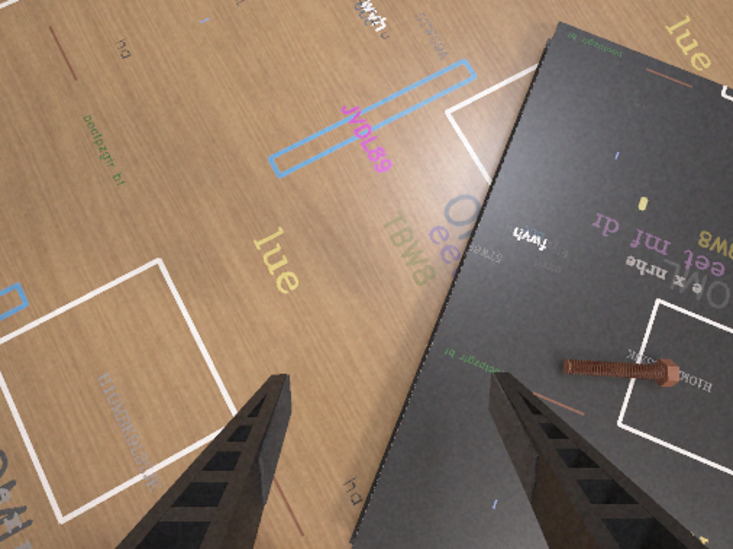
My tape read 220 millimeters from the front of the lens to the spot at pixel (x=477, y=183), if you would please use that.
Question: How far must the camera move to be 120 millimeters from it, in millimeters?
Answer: 100 millimeters

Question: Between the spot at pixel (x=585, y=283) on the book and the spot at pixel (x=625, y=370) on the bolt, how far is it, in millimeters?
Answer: 39 millimeters

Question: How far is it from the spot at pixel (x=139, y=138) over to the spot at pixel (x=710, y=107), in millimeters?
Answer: 270 millimeters

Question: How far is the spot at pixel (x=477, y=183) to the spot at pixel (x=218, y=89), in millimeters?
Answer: 134 millimeters

